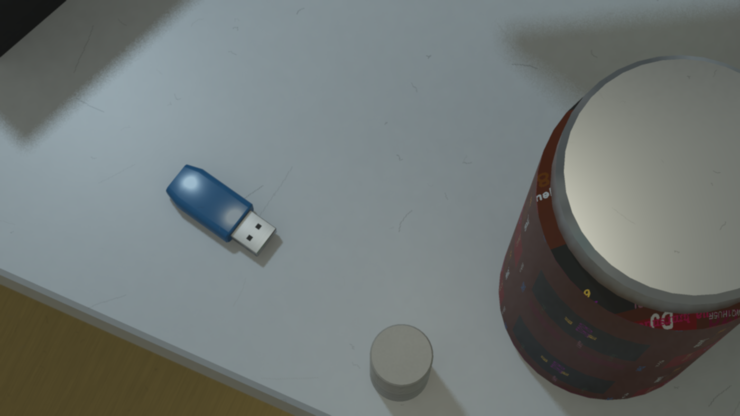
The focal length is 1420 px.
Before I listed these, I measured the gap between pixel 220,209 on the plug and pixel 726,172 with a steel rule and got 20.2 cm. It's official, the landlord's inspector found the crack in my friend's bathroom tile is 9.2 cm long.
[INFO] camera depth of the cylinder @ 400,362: 47.2 cm
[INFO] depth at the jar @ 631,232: 37 cm
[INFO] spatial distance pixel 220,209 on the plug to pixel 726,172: 20.2 cm
